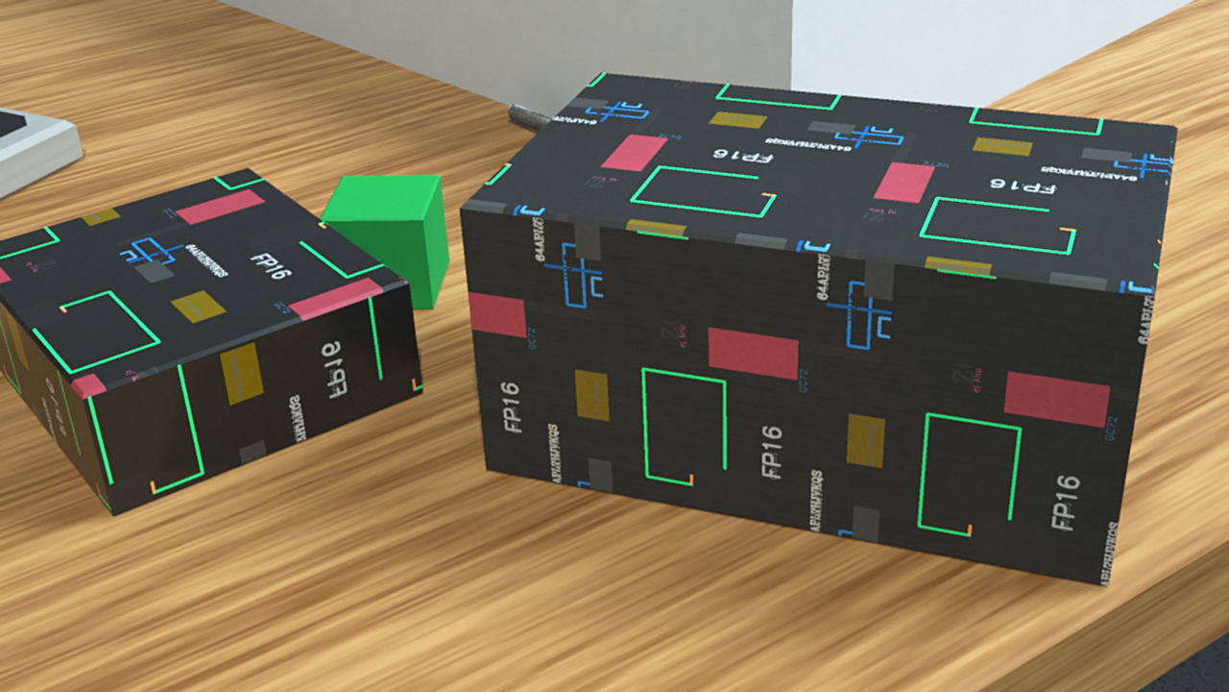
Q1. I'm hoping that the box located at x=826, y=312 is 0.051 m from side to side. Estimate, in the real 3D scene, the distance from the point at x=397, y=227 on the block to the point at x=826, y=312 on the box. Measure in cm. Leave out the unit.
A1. 13.1

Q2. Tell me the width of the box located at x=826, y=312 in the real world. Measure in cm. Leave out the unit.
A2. 12.1

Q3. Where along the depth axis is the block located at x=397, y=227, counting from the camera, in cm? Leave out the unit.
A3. 35.5

